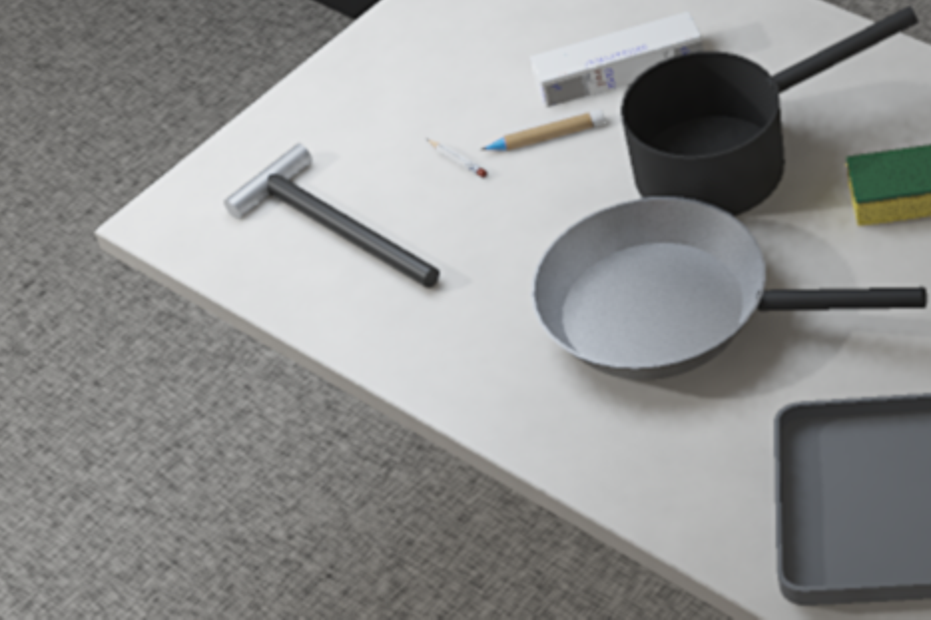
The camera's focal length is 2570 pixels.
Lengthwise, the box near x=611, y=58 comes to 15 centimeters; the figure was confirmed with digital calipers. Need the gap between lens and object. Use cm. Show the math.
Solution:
Physical size = 15.0 cm (as stated)
Endpoints: (535, 83), (700, 36)
Size in the image = sqrt((700 - 535)^2 + (83 - 36)^2) = 172 px
Distance = focal length * physical size / size in the image = 2570 * 15.0 / 172 = 224.1 cm
